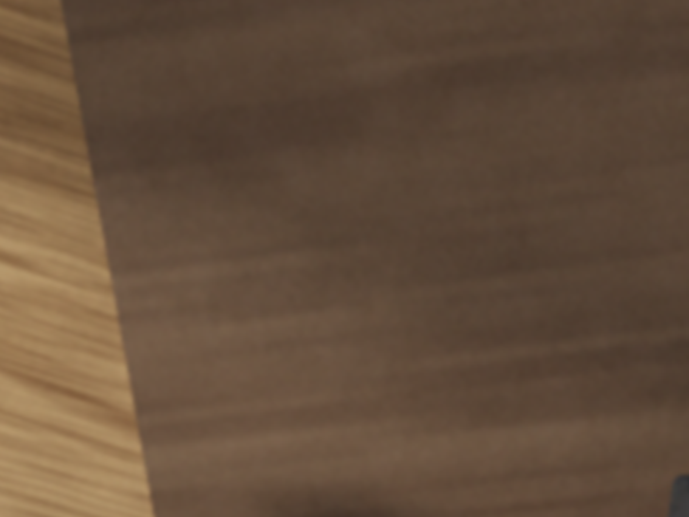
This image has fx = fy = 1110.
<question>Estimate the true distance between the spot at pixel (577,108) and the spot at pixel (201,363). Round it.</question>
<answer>Straight line: 0.06 m.</answer>
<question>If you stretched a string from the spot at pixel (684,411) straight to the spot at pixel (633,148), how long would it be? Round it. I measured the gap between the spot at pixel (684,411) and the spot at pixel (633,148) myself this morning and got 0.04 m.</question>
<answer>0.04 m, going by the figure you gave.</answer>
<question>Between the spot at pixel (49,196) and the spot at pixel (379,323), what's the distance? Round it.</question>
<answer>I get 0.05 m.</answer>
